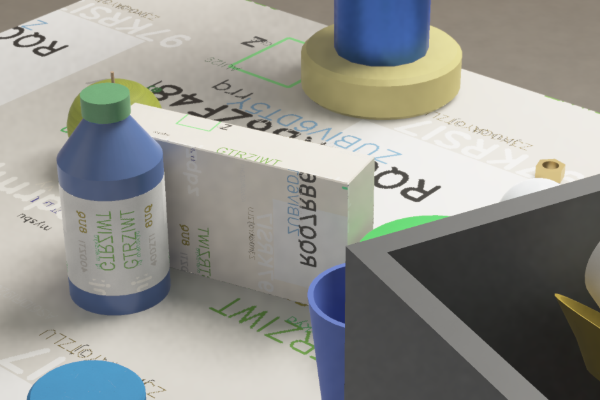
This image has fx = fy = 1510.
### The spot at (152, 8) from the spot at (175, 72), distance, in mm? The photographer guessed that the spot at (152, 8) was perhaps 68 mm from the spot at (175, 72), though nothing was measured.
142 mm

